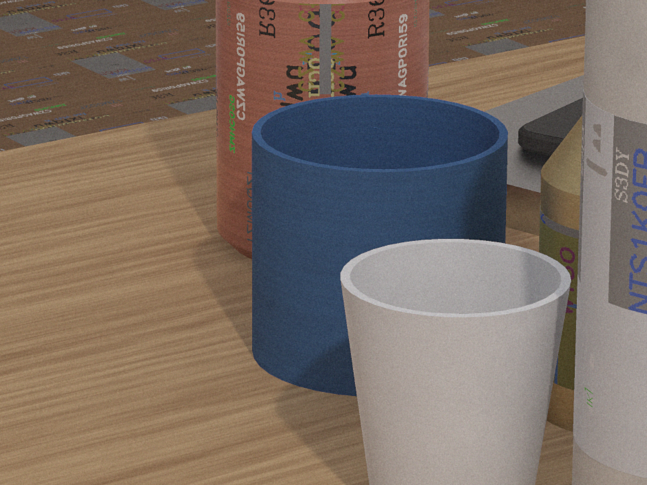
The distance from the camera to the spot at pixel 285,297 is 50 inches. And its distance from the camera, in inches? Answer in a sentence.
The spot at pixel 285,297 has a depth from the camera of 50 inches.

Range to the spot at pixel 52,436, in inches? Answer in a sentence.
The spot at pixel 52,436 sits 48.5 inches from the camera.

